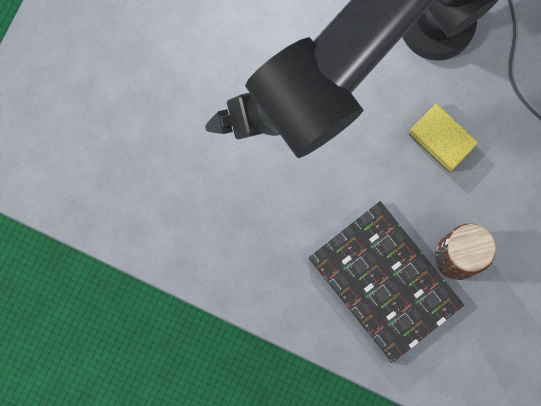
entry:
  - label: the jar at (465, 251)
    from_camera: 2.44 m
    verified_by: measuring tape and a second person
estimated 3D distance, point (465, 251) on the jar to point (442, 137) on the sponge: 0.28 m
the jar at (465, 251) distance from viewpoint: 2.44 m
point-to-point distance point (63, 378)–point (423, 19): 1.72 m
